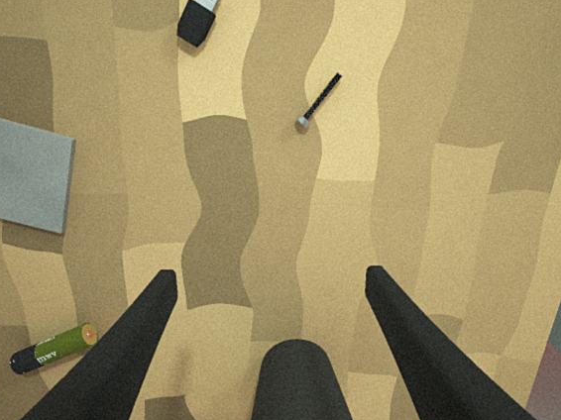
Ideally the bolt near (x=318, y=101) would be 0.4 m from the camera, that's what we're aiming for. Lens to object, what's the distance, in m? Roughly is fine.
Approx. 0.25 m
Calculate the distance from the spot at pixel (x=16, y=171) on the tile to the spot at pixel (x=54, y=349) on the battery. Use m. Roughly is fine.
Approx. 0.14 m
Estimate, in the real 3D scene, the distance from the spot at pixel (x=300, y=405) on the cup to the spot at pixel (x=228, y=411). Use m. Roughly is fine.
Approx. 0.13 m
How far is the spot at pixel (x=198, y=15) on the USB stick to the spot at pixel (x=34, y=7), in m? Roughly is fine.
Approx. 0.1 m
